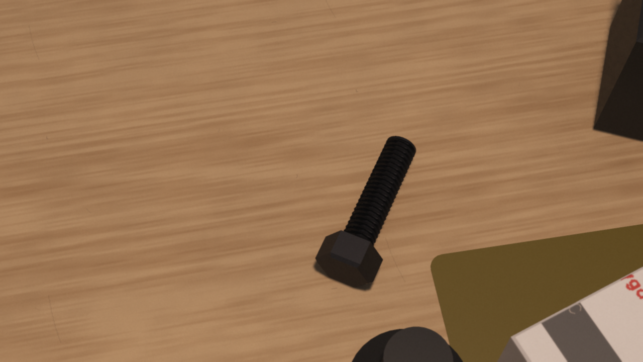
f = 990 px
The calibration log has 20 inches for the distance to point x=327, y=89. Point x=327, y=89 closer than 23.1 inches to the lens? yep
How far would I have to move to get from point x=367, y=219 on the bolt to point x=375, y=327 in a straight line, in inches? 1.9 inches
